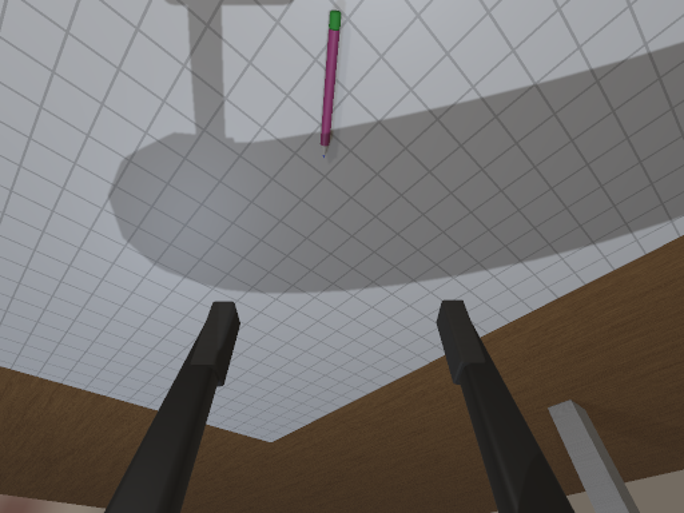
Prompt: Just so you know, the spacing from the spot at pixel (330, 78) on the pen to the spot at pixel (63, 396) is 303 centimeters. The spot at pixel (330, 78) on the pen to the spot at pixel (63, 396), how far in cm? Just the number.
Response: 303

